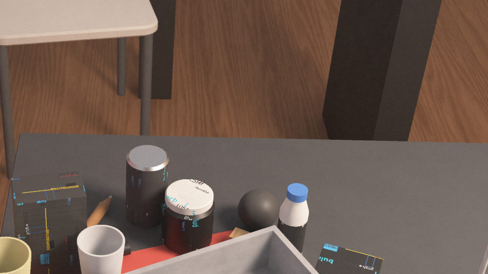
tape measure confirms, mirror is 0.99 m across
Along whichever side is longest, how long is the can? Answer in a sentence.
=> Along its longest axis, the can measures 0.13 m.
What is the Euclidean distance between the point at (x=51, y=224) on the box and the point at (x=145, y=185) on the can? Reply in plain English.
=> Straight-line distance, the point at (x=51, y=224) on the box to the point at (x=145, y=185) on the can: 0.19 m.
